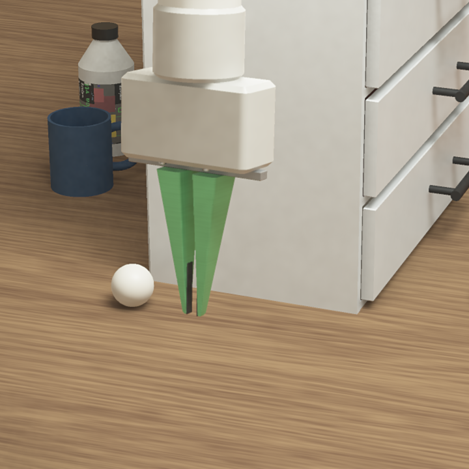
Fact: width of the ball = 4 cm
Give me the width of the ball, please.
4 cm wide.
